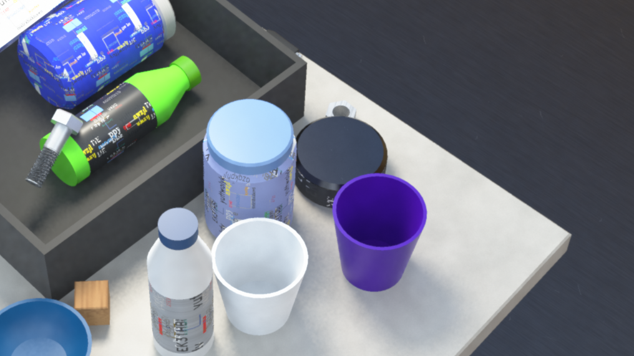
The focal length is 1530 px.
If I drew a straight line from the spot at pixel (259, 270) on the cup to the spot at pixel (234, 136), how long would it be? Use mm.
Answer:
124mm
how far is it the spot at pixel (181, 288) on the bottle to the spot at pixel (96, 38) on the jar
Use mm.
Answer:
304mm
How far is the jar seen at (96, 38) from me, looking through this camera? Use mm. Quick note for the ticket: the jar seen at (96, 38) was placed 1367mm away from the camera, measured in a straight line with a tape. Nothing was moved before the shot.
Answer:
1367mm
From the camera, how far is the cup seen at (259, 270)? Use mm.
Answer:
1295mm
